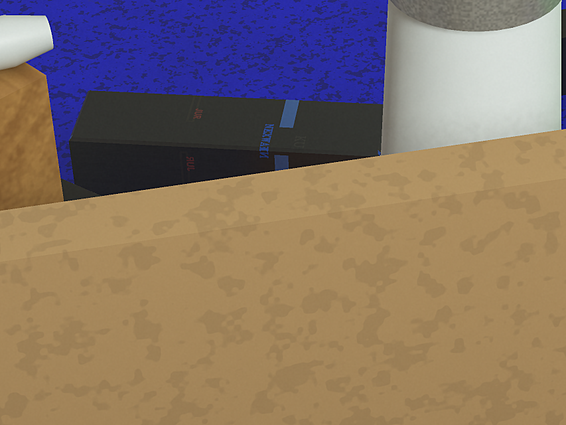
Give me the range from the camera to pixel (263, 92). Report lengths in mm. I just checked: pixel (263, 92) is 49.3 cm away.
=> According to the information above, 493 mm.
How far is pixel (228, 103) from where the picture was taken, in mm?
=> It's 400 mm away.
